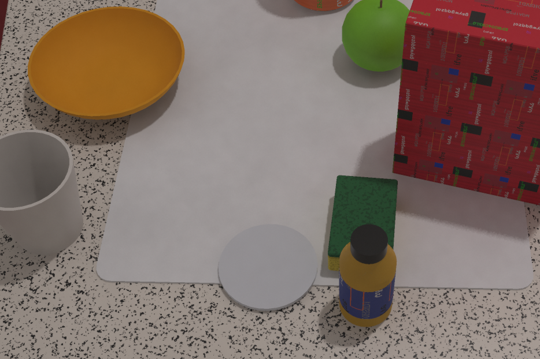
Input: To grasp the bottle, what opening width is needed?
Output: 4.5 centimetres
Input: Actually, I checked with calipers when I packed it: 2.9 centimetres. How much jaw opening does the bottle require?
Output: 2.9 centimetres
